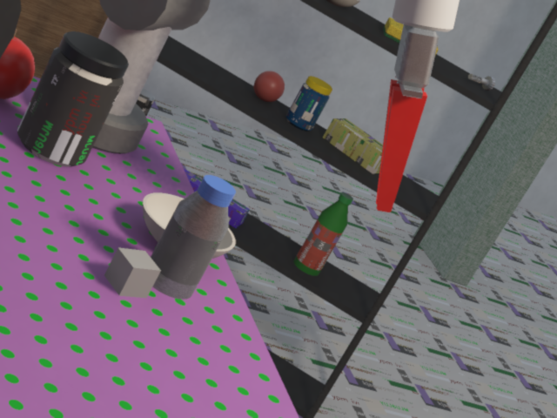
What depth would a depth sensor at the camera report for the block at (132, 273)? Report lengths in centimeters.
101.1
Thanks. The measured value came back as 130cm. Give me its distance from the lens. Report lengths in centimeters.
130
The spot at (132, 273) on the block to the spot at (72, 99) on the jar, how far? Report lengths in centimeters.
28.5
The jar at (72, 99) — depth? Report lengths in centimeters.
148.2
